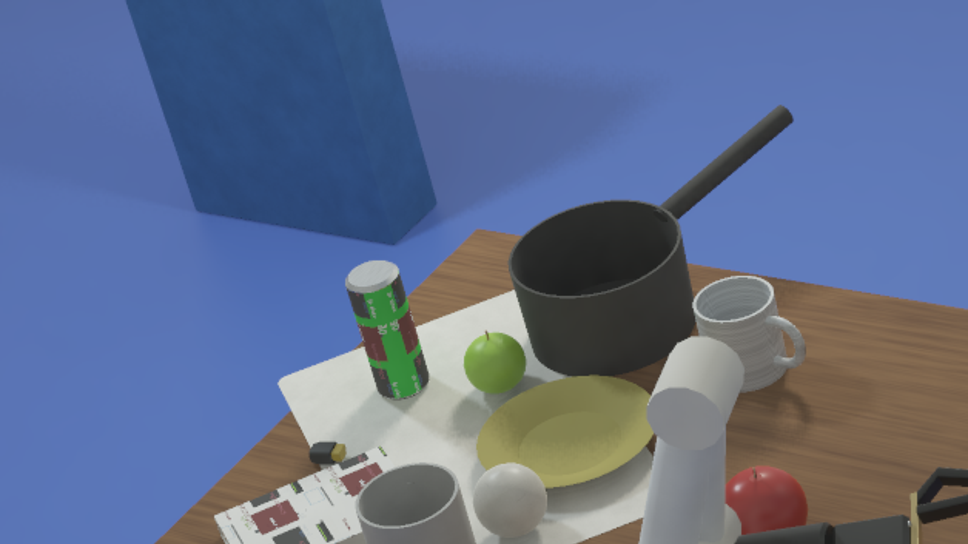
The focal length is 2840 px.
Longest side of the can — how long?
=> About 0.5 ft
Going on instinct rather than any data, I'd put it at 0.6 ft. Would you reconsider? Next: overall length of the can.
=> About 0.5 ft
